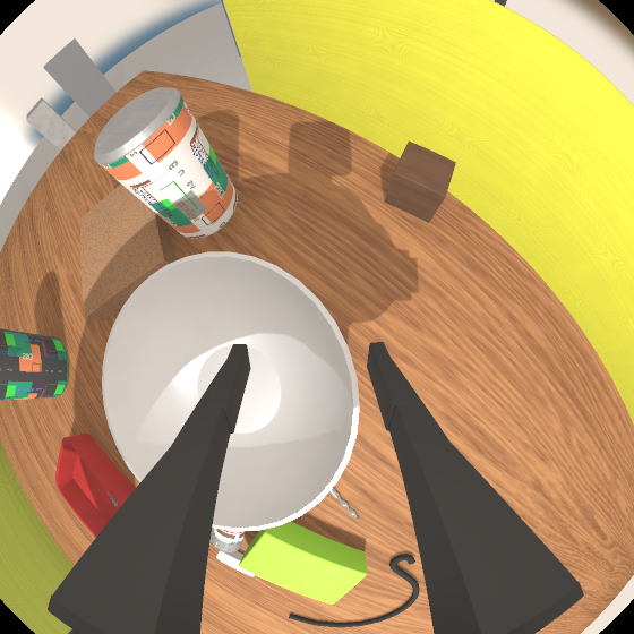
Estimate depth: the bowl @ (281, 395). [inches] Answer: 7.2 in
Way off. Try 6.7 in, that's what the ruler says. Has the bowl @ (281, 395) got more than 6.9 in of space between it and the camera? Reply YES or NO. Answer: NO
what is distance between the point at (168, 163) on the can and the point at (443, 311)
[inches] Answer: 7.9 in
